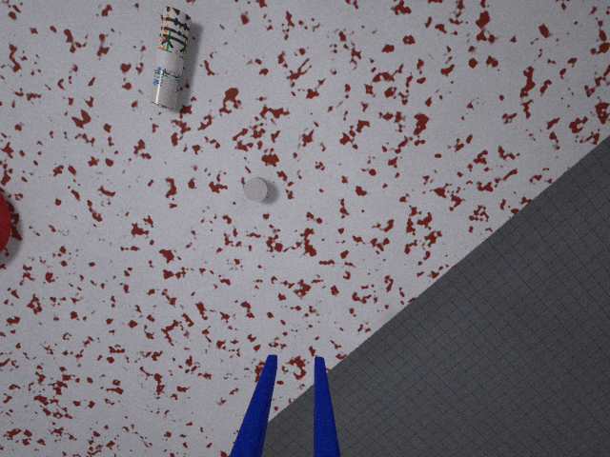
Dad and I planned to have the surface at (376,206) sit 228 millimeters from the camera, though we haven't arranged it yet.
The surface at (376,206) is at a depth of 254 millimeters.
